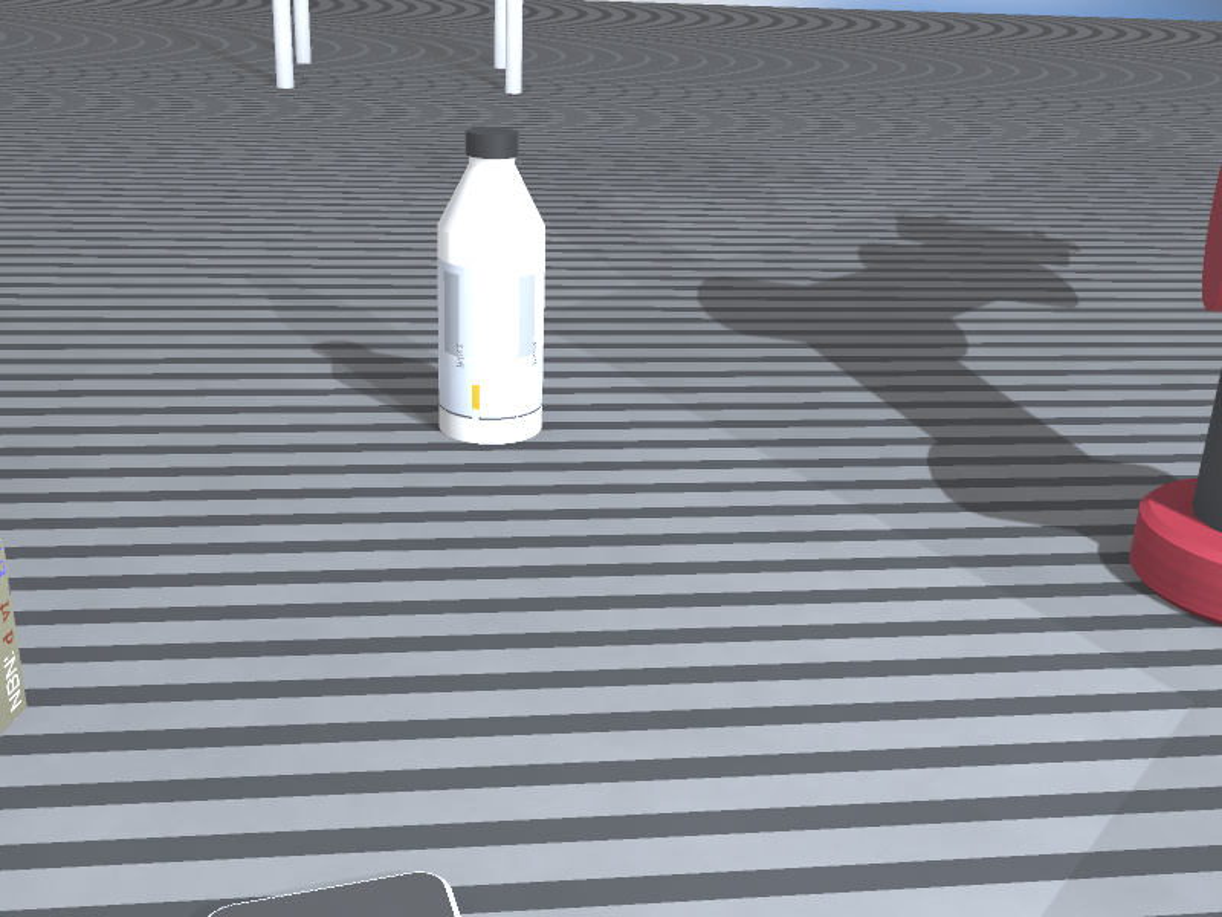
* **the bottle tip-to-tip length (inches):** 7.1
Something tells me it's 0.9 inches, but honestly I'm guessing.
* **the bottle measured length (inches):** 7.1
